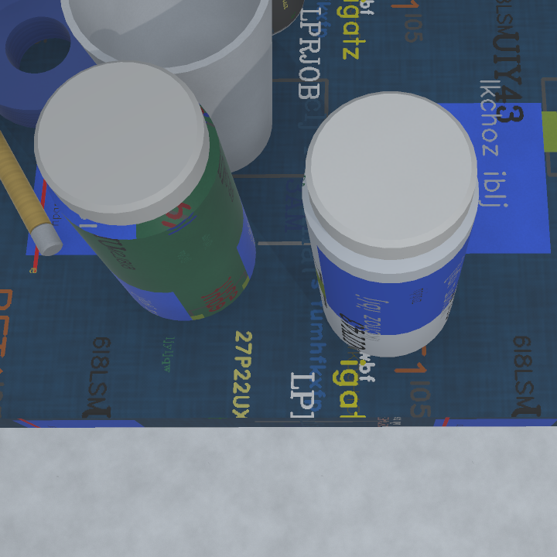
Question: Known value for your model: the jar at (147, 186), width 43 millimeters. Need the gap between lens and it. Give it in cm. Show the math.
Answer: Actual span ≈ 4.3 cm (as stated)
Opposite edges: (83, 238), (219, 141)
Apparent span = sqrt((219 - 83)^2 + (238 - 141)^2) = 167 px
Focal length ≈ 930 px
Depth = focal length * actual span / apparent span = 930 * 4.3 / 167 = 23.9 cm
